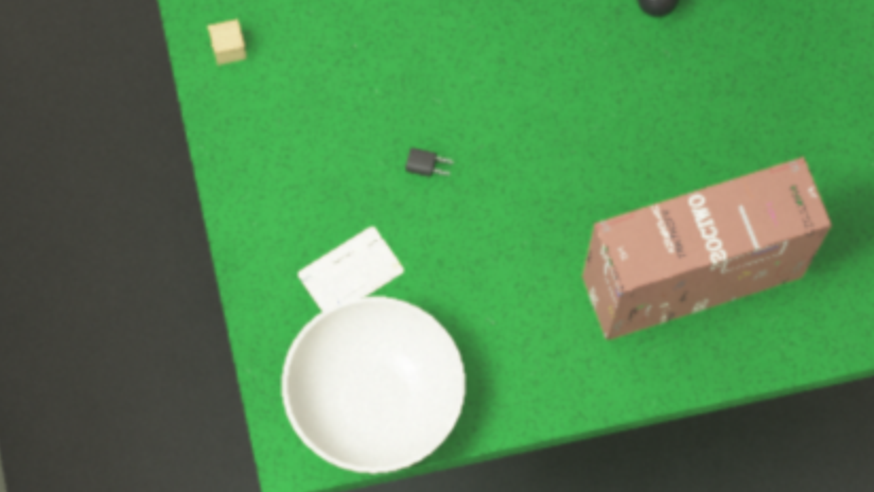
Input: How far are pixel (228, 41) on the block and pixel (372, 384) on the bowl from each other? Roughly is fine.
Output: 37 centimetres
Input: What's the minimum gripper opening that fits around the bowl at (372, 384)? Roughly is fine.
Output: 16 centimetres
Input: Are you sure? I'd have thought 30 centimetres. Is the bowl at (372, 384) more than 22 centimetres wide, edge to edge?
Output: No
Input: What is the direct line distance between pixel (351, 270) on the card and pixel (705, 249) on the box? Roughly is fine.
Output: 35 centimetres
